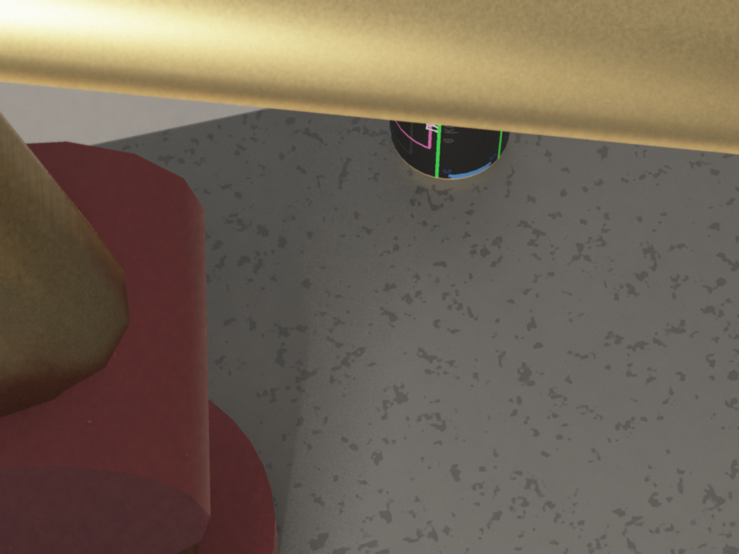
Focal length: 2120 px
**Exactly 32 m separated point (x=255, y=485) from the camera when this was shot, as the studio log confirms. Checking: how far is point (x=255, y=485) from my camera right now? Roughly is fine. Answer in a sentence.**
Roughly 32 inches. The 32 m figure must have the wrong number or unit.

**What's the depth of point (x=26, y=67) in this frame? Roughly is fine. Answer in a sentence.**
That's 18 inches.

